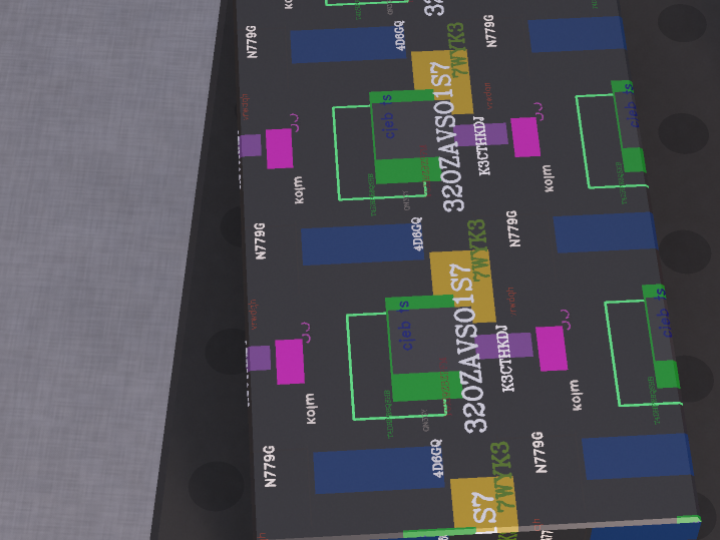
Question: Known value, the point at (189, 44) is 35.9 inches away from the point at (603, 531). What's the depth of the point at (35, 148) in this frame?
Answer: Around 47.4 inches

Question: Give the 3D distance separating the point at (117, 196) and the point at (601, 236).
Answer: Around 32.4 inches

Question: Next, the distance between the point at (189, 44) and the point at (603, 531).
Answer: 35.9 inches

